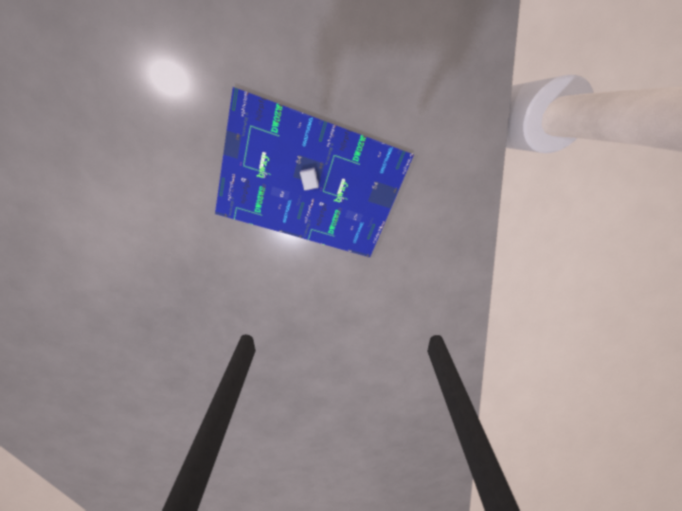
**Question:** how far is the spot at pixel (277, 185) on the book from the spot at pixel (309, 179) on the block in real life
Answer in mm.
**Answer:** 50 millimetres

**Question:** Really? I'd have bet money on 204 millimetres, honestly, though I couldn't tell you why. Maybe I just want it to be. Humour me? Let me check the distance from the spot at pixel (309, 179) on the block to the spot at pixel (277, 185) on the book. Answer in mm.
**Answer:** 50 millimetres

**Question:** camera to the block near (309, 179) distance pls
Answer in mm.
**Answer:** 351 millimetres

